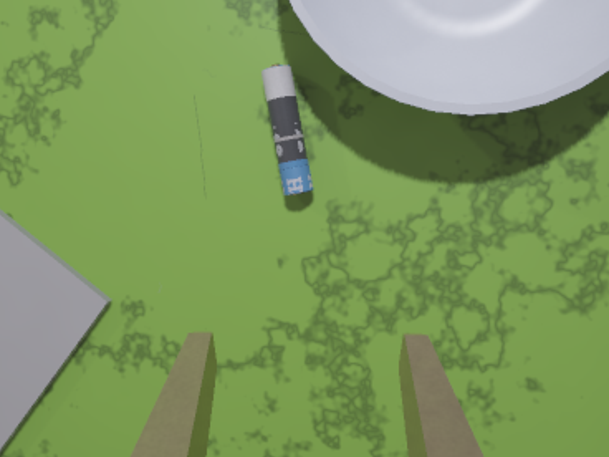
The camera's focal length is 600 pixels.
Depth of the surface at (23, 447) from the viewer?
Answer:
239 millimetres
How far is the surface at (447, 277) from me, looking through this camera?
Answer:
212 millimetres
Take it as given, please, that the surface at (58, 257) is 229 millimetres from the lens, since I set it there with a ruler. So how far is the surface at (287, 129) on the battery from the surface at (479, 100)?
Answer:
63 millimetres
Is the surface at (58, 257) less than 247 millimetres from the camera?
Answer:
yes
